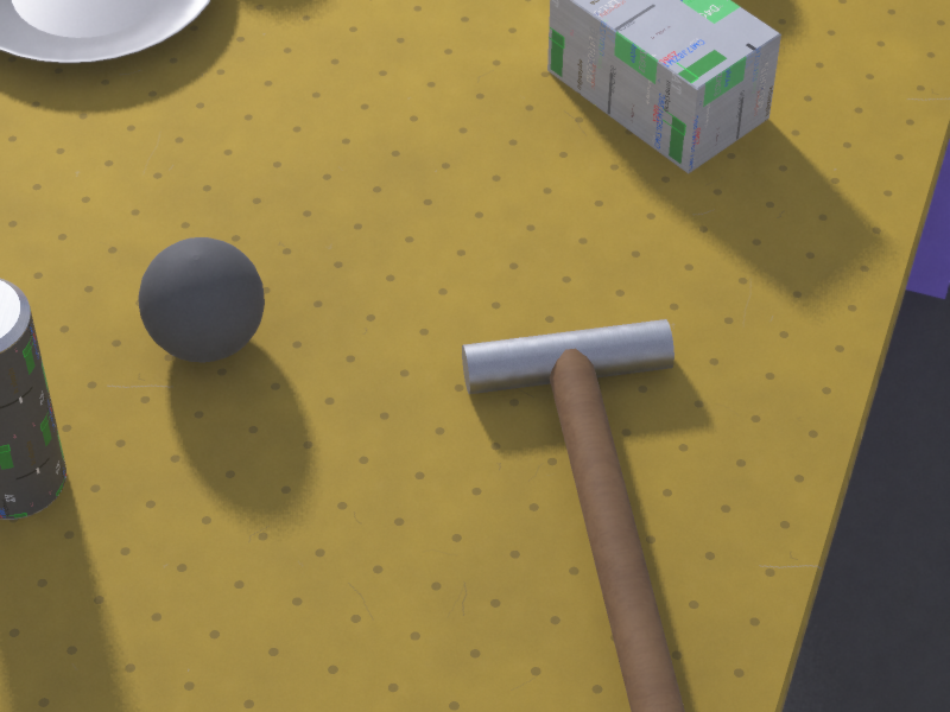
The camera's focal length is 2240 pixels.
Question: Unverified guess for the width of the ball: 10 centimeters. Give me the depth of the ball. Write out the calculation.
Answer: True span ≈ 6.5 cm
Edges: (139, 299), (264, 299)
Span in the image = 264 - 139 = 125 px
Depth = focal length · true span / span in the image = 2240 · 6.5 / 125 = 116.5 cm
